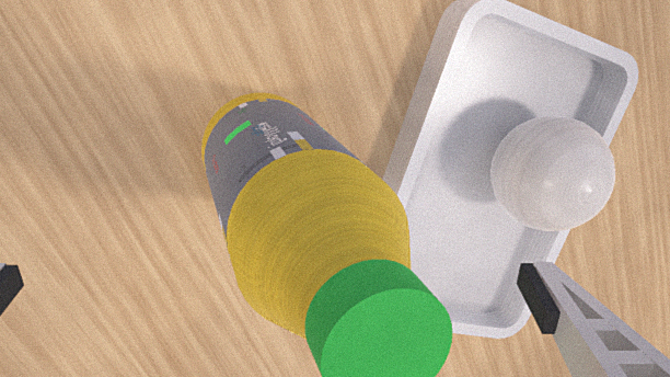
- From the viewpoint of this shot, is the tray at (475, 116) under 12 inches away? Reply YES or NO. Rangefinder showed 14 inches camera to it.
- NO.
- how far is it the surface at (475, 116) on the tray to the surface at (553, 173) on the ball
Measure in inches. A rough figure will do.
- I get 3 inches.
